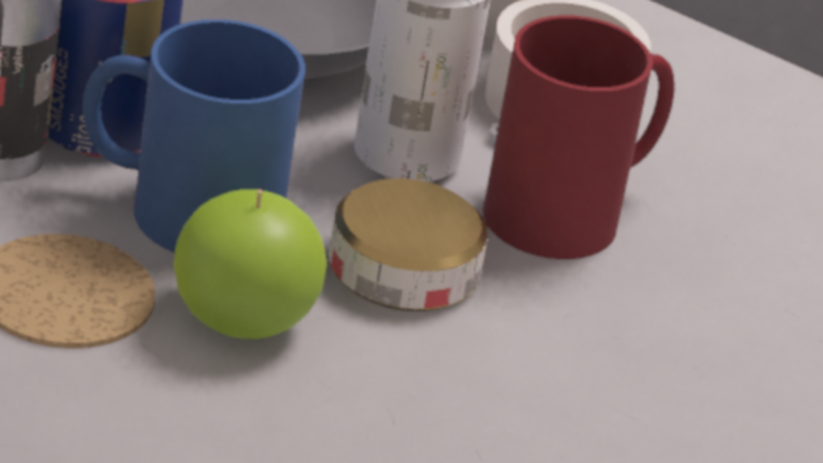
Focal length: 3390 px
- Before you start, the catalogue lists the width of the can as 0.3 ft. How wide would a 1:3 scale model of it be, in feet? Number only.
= 0.1
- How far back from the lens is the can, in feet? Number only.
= 6.6
